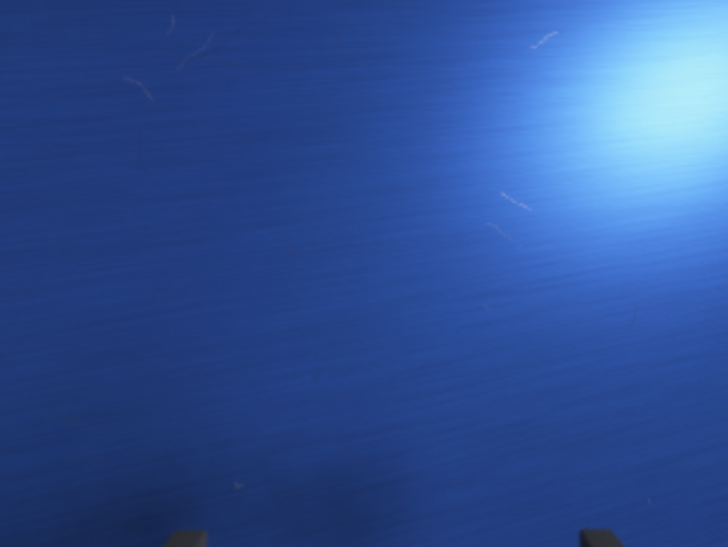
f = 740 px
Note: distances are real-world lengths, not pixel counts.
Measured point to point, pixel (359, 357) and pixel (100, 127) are 8.7 cm apart.
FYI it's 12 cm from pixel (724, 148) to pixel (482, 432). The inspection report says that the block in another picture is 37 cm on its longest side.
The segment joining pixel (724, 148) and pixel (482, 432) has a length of 12 cm.
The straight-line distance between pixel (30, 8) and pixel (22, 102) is 2.4 cm.
